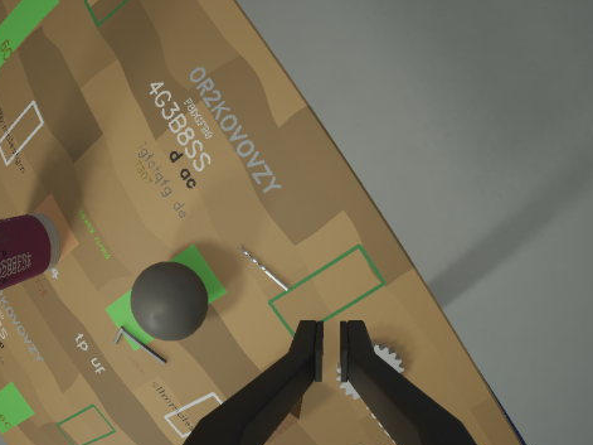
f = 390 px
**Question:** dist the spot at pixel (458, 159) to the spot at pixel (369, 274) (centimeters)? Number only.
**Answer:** 93

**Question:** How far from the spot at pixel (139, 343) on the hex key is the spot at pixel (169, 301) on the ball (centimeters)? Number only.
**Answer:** 10

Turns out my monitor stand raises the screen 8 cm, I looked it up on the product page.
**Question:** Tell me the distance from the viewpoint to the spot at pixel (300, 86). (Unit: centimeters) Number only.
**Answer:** 110

